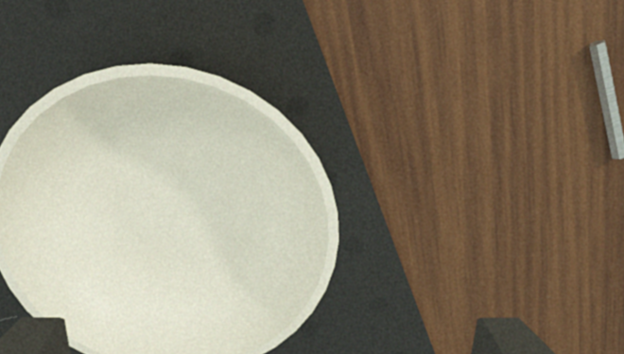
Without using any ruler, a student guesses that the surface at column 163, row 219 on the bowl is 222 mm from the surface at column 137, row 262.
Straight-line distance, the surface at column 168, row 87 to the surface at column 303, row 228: 63 mm.
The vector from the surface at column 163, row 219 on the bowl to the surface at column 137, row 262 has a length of 21 mm.
